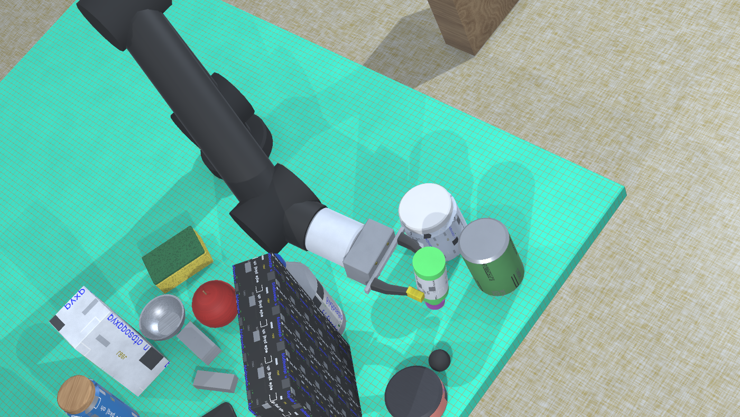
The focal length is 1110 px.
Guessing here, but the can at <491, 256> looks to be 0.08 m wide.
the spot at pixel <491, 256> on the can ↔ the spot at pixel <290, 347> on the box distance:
0.33 m
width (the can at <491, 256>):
0.07 m
